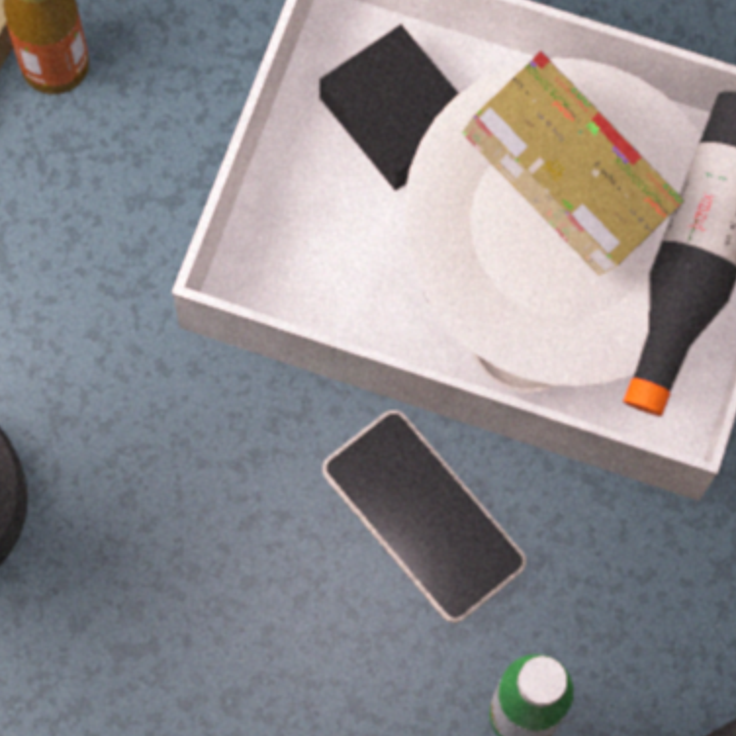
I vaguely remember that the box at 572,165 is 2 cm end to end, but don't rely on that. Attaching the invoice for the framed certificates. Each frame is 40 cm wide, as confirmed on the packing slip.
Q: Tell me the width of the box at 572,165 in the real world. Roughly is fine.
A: The true width of the box at 572,165 is 8 cm.
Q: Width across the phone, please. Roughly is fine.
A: The phone measures 7 cm across.
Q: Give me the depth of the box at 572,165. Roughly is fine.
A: The camera sees the box at 572,165 at a depth of 150 cm.
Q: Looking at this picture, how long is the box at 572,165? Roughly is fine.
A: The span of the box at 572,165 along its longest direction is 14 cm.
